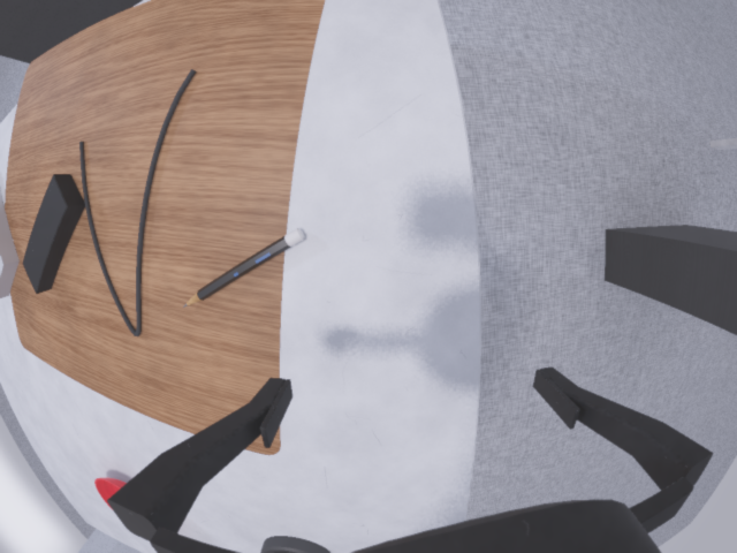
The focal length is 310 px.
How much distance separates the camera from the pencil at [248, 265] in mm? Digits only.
187
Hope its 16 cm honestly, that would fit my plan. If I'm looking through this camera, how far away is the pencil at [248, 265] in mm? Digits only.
187
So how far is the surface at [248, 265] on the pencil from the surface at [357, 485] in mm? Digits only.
213
